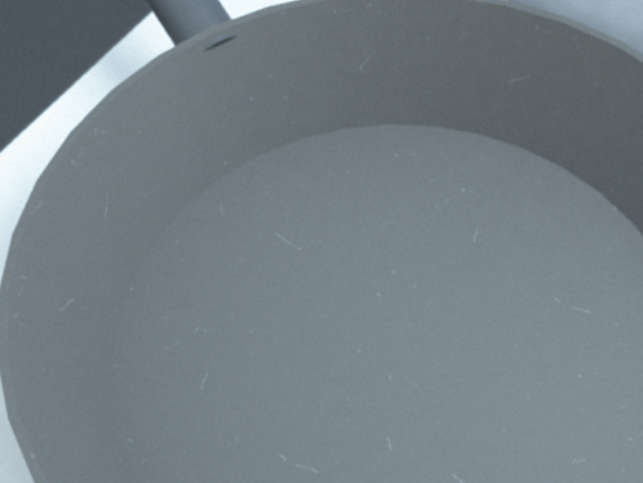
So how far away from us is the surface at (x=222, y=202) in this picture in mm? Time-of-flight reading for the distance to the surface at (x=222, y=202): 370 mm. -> 370 mm
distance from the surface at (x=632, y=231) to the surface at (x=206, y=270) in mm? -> 118 mm
